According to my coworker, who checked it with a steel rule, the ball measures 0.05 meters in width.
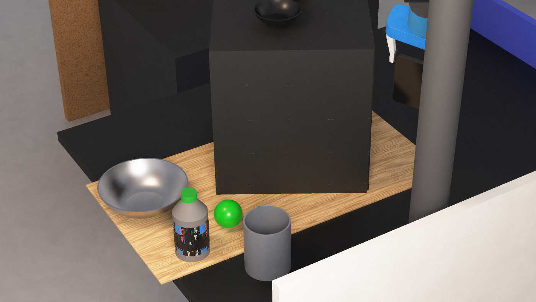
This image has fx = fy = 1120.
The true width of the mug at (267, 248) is 0.08 meters.
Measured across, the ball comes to 0.05 meters.
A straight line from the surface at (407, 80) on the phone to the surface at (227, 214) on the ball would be 0.38 meters long.
